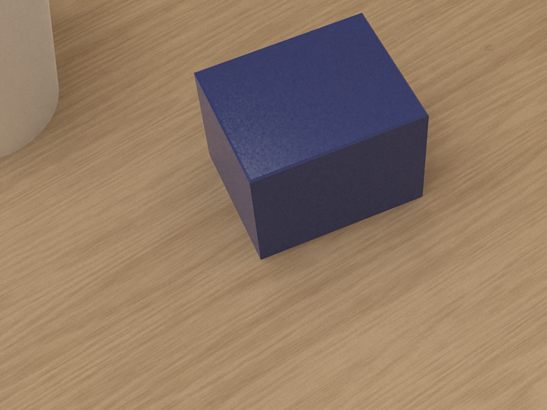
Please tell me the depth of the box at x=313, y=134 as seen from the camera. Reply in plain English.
Somewhere near 38.1cm.
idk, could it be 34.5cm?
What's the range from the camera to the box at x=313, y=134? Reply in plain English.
Roughly 38.1cm from the viewpoint.
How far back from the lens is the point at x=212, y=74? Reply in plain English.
The camera is 39.9cm from the point at x=212, y=74.
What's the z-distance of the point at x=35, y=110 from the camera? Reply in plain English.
About 44cm.
